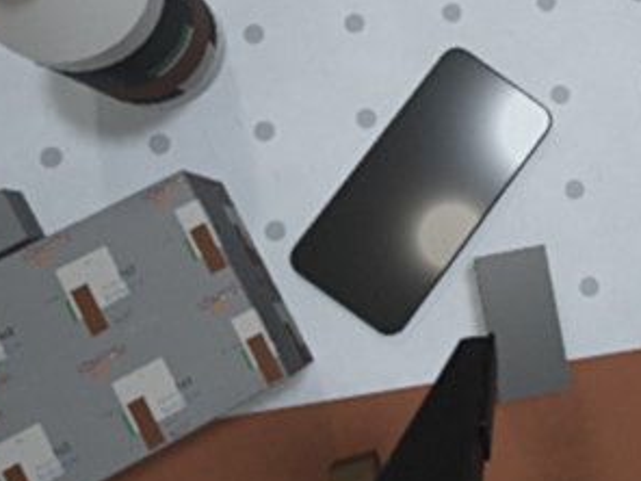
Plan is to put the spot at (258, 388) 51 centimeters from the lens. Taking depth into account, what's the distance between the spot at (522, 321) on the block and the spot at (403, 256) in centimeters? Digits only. 7.3
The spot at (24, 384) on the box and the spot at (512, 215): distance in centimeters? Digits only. 23.2
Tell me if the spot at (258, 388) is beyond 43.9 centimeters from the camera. no
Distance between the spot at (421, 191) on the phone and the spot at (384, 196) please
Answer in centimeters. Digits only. 1.9
